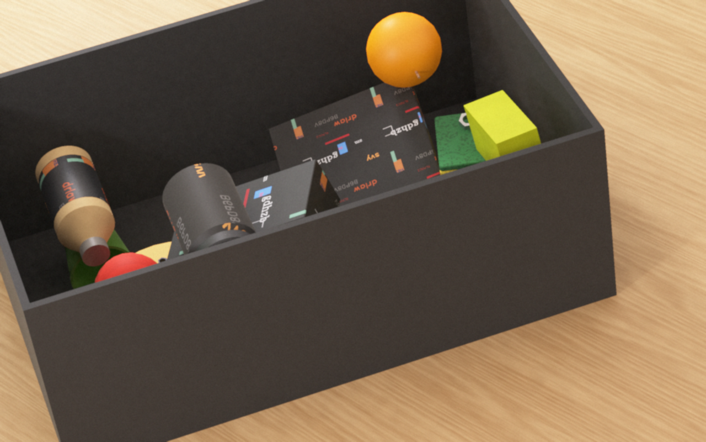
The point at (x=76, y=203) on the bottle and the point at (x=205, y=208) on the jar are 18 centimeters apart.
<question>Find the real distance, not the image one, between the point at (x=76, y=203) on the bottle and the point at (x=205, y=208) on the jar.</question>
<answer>18 centimeters</answer>
